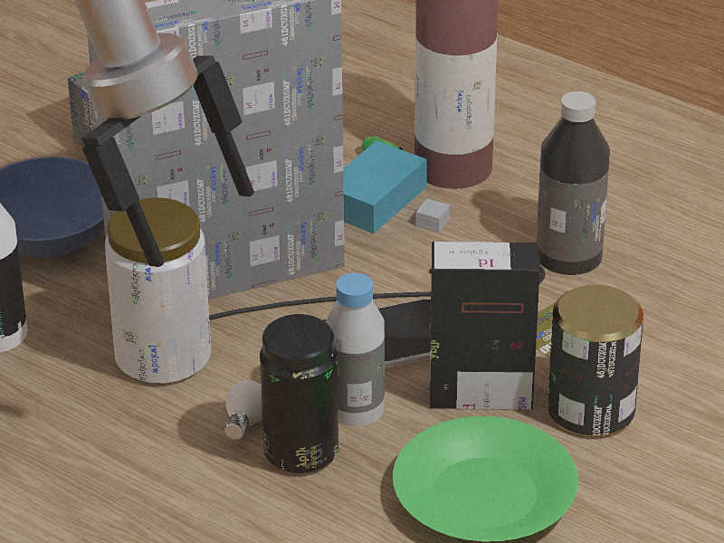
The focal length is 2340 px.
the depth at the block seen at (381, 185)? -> about 2.19 metres
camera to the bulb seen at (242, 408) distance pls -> about 1.94 metres
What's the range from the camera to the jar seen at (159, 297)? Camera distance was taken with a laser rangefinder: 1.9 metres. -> 1.9 metres
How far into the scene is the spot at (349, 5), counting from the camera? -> about 2.45 metres
